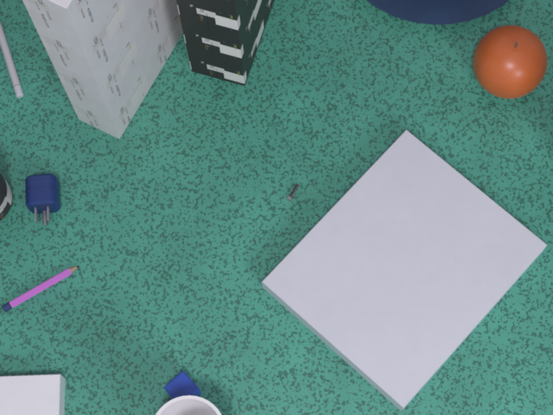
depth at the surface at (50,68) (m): 1.272
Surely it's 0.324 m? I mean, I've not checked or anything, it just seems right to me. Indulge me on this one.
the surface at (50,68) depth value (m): 1.272
